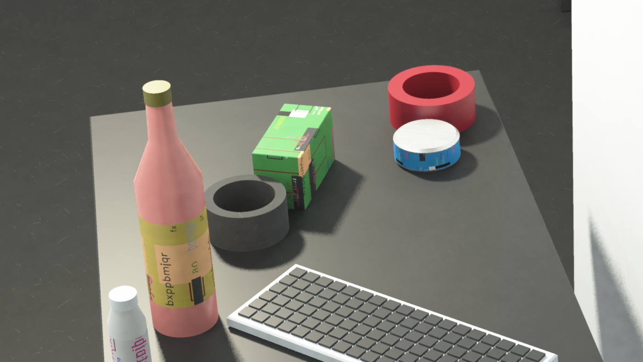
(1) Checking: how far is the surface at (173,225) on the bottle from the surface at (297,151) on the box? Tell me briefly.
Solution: Somewhere around 0.31 m.
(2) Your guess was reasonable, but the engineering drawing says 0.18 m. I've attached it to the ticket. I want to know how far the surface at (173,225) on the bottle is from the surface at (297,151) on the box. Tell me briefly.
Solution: The answer is 0.18 m.
